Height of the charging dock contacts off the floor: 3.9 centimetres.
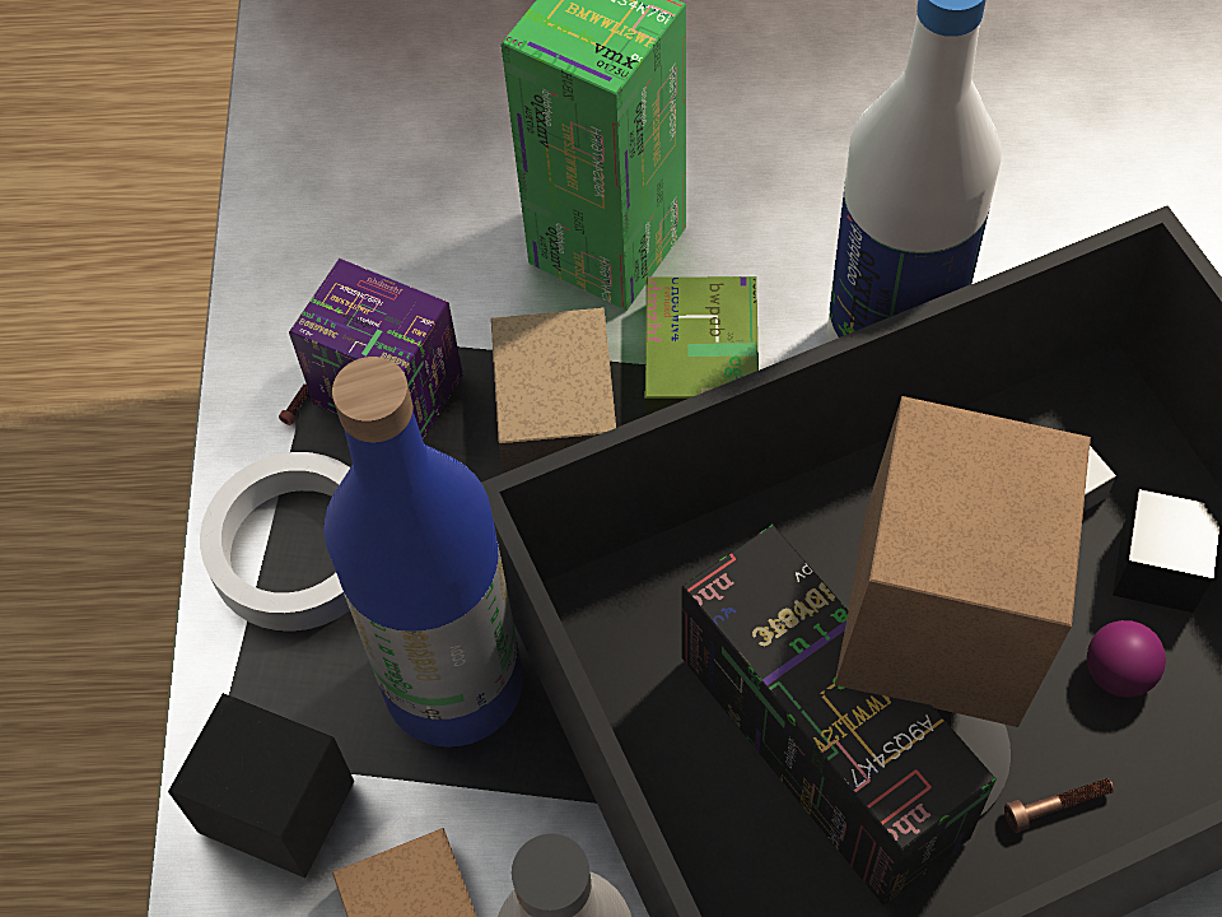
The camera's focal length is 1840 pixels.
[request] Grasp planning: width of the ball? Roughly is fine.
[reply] Looks like 4 centimetres.
